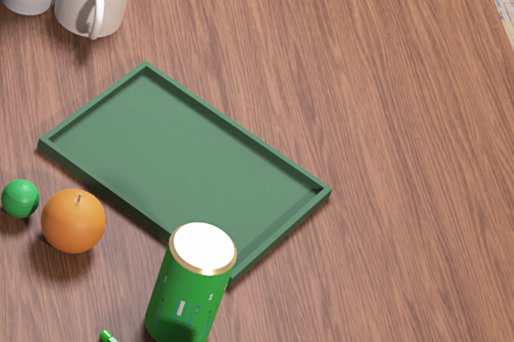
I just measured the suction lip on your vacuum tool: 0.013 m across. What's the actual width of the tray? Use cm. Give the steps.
Distance from the camera ≈ 211.0 cm
Edges: (90, 100), (282, 239)
Size in the image = √((282 - 90)² + (239 - 100)²) = 237 px
Focal length ≈ 1980 px
Physical size = distance from the camera · size in the image / focal length = 211.0 · 237 / 1980 = 25.3 cm
